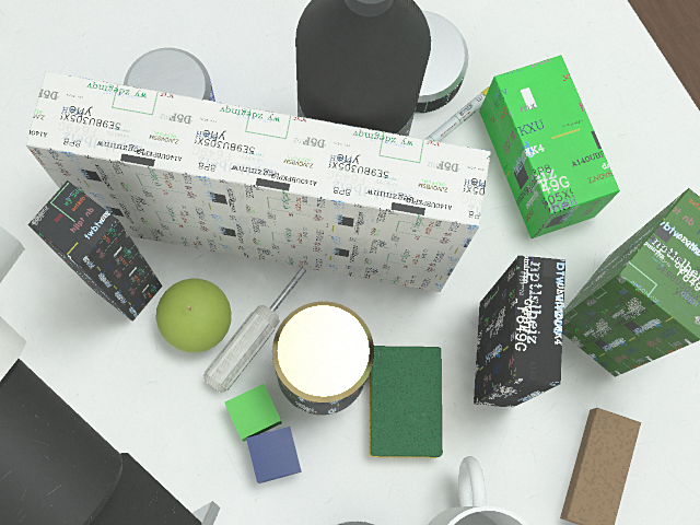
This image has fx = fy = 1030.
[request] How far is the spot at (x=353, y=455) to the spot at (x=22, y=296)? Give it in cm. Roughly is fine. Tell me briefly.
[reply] 30 cm or so.
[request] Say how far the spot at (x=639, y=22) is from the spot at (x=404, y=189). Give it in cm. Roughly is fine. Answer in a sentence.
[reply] That's roughly 39 cm.
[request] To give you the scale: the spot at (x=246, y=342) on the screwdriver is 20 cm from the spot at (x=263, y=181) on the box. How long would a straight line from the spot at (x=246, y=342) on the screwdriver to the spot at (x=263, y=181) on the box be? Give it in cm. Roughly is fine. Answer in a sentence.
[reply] It's 20 cm, as stated.
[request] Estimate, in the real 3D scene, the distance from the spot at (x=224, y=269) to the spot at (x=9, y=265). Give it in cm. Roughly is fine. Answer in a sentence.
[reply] It comes to 45 cm.
